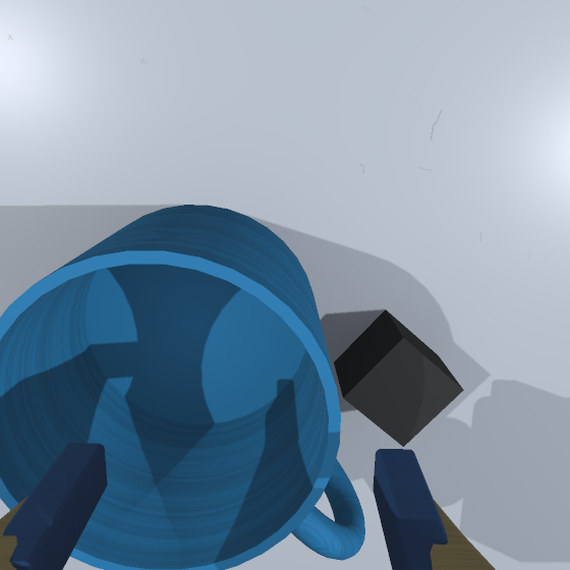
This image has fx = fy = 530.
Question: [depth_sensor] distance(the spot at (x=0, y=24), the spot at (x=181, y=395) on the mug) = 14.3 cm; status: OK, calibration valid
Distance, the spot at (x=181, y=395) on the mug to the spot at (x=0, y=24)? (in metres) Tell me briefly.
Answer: It's 0.143 metres, as stated.

